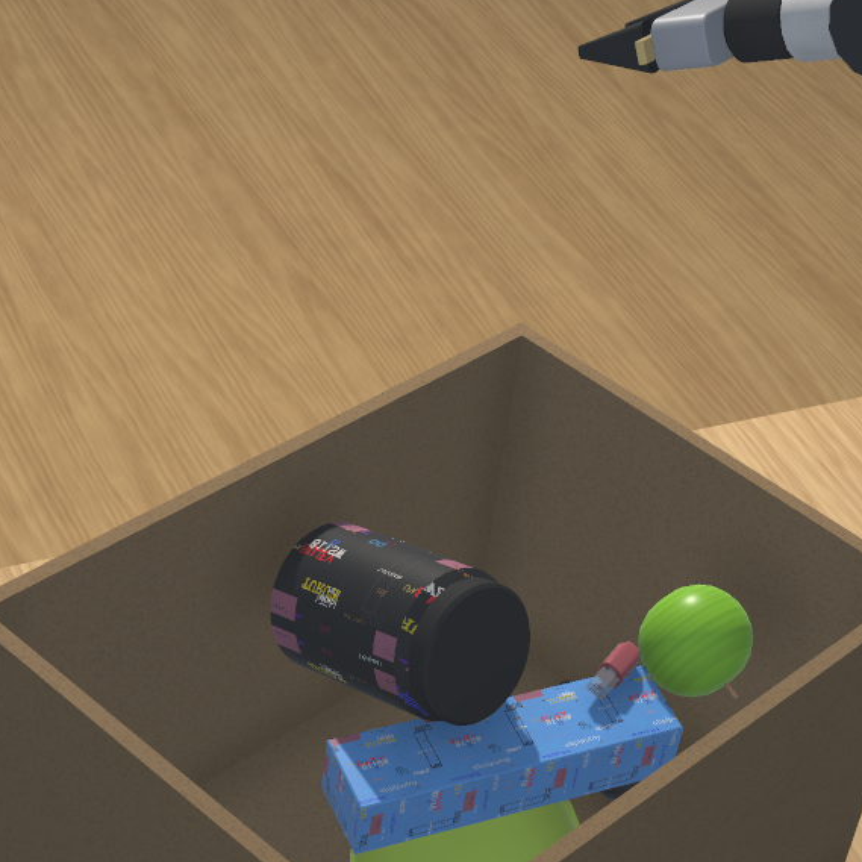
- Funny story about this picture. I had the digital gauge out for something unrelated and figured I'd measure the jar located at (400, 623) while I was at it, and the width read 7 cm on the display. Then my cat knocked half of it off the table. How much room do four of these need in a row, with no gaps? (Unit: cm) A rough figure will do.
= 28
